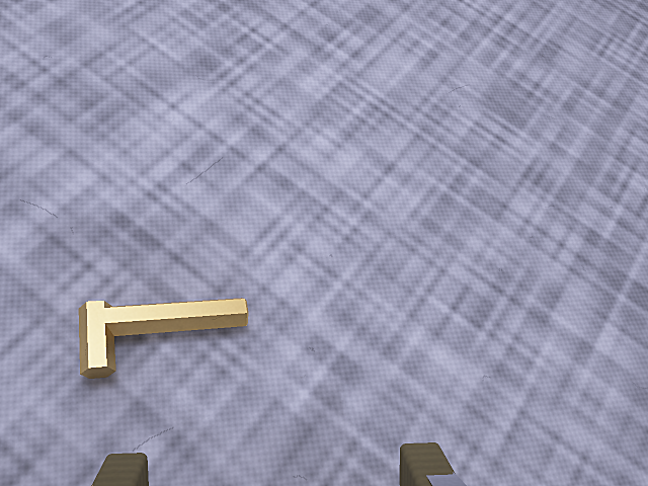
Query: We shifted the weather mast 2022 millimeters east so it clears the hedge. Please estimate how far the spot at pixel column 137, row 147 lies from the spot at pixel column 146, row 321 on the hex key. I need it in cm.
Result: ~6.5 centimeters
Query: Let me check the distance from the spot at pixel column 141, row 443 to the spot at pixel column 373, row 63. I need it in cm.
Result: ~16.5 centimeters
